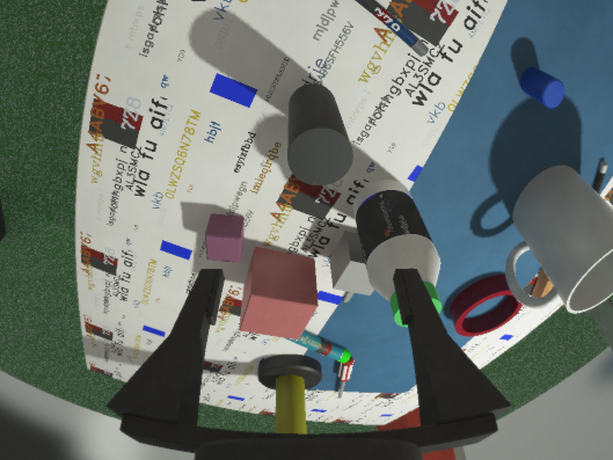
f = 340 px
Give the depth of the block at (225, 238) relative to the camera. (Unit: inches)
10.1 in
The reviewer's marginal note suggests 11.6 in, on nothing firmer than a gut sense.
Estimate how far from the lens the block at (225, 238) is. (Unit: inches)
10.1 in
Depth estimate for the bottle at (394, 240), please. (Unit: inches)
8.3 in
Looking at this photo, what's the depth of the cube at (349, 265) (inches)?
10.6 in
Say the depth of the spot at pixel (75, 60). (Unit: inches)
34.1 in
